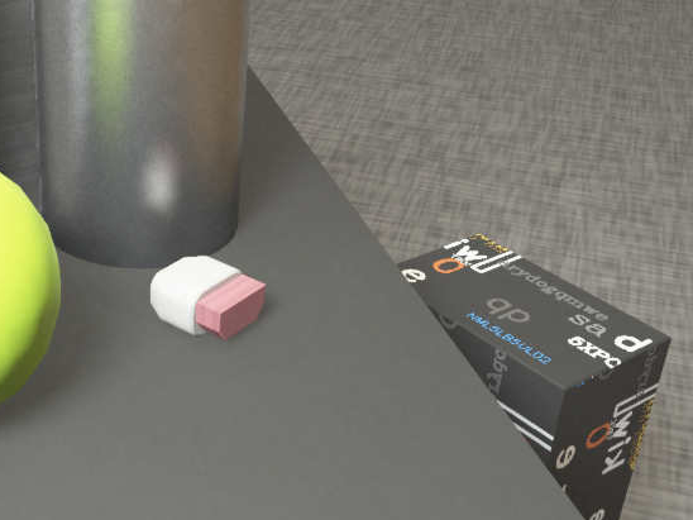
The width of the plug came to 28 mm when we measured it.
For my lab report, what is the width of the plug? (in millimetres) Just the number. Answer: 28
